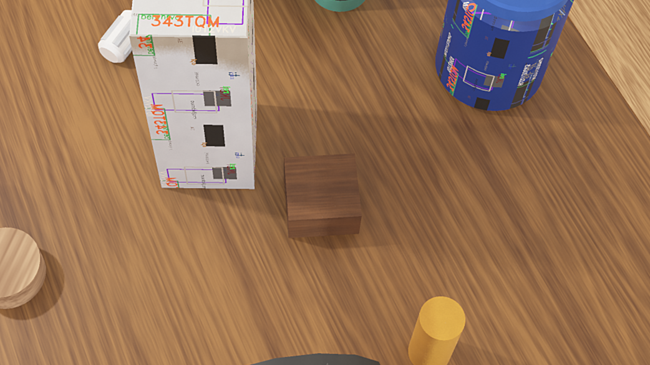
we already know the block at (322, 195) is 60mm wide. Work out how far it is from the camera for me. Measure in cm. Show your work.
True span = 6.0 cm (your figure)
Endpoints: (285, 197), (359, 193)
Span in the image = √((359 − 285)² + (197 − 193)²) = 74 px
Focal length ≈ 1100 px
Depth = focal length × true span / span in the image = 1100 × 6.0 / 74 = 89.2 cm
